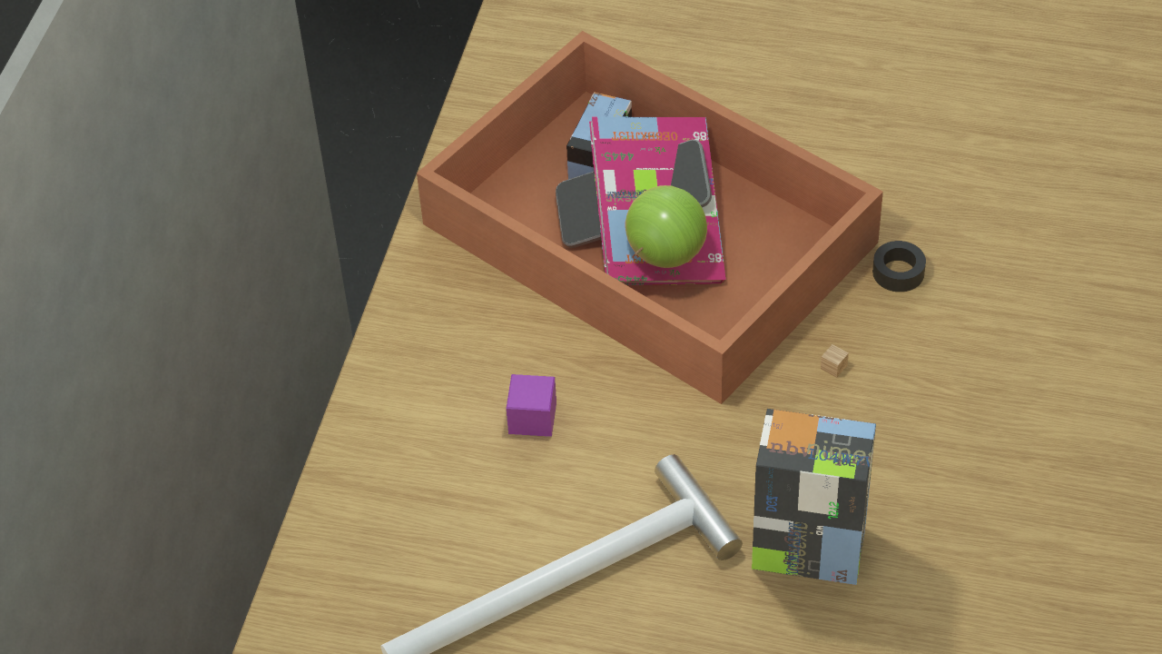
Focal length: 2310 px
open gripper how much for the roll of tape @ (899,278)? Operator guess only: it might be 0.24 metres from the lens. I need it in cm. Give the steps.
Depth: about 226.6 cm
Edge pixels: (874, 263), (924, 269)
Apparent size = sqrt((924 - 874)^2 + (269 - 263)^2) = 50 px
Physical size = depth * apparent size / focal length = 226.6 * 50 / 2310 = 4.9 cm
